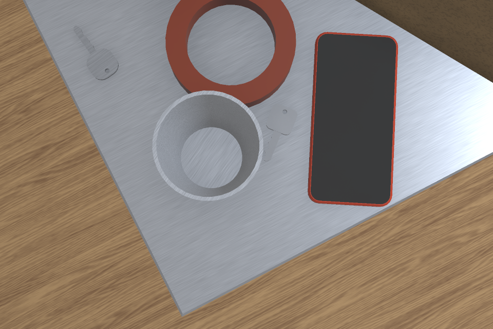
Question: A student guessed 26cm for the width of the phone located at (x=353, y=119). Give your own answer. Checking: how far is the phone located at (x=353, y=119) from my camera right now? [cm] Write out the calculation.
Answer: Real span ≈ 7.2 cm
Endpoints: (311, 117), (395, 121)
Span in the image = √((395 - 311)² + (121 - 117)²) = 84 px
Focal length ≈ 830 px
Distance from the camera = focal length × real span / span in the image = 830 × 7.2 / 84 = 71.1 cm
